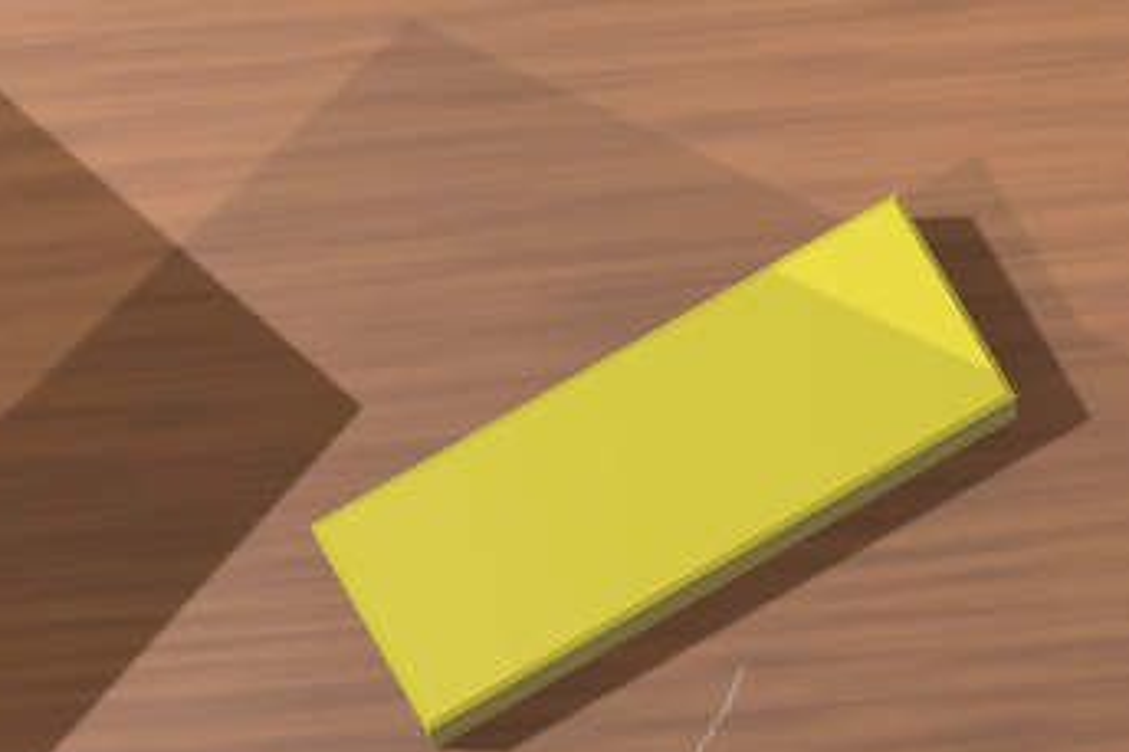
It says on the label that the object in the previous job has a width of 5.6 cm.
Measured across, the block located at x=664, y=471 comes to 3 cm.
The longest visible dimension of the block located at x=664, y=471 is 8 cm.
